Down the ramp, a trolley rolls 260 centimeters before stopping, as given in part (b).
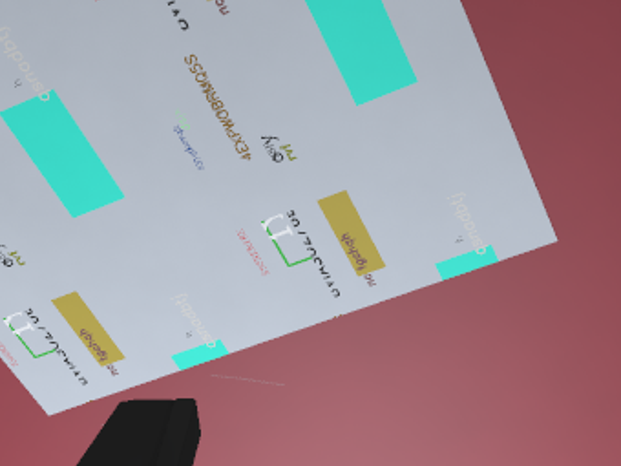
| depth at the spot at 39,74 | 42.7 centimeters |
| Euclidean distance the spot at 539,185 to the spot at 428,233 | 5.9 centimeters |
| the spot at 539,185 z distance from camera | 42.7 centimeters |
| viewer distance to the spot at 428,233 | 44.7 centimeters |
